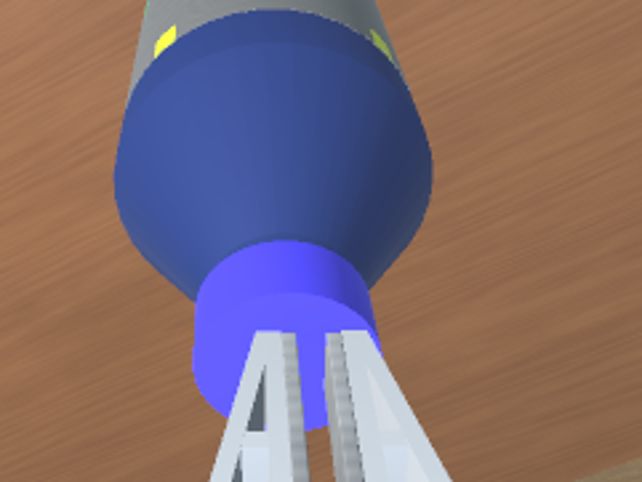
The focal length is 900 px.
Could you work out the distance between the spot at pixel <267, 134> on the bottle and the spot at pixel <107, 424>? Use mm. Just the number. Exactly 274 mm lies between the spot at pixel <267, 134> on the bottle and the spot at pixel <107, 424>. 274
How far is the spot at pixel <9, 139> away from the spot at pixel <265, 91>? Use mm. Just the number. 179
